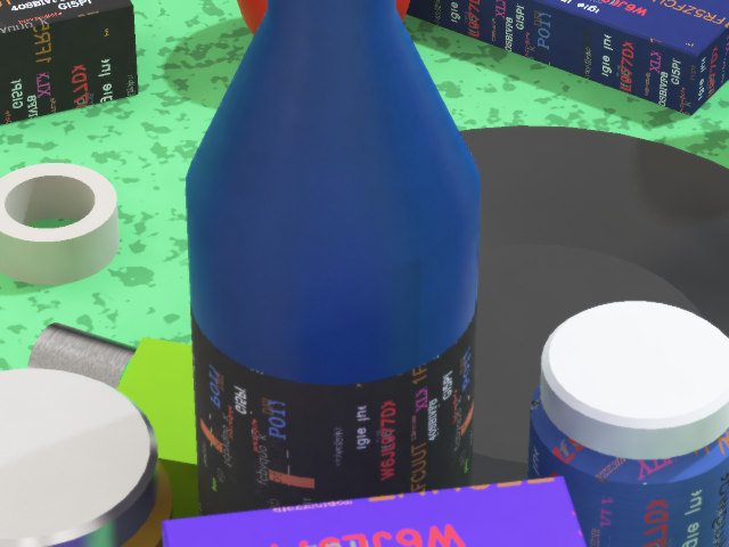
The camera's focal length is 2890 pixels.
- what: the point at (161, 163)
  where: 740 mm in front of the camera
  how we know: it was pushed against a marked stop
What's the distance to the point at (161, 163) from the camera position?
740 mm.
